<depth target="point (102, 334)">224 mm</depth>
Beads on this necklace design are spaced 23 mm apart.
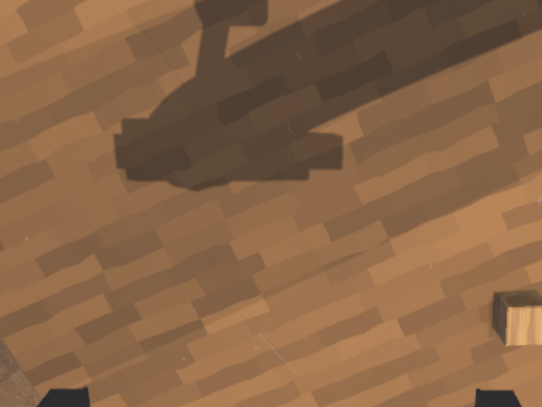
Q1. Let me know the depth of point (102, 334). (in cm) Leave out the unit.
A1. 22.4

